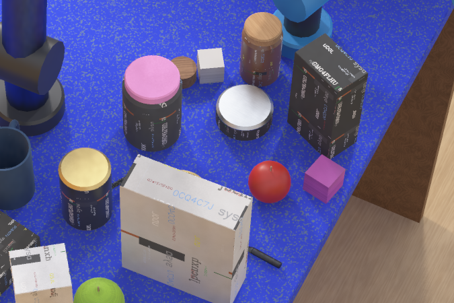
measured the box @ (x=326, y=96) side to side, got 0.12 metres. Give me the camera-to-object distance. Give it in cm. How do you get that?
Physical span ≈ 12.0 cm (your figure)
Edge pixels: (291, 89), (362, 102)
Span in the image = √((362 - 291)² + (102 - 89)²) = 72 px
Focal length ≈ 1690 px
Depth = focal length × physical span / span in the image = 1690 × 12.0 / 72 = 281.7 cm
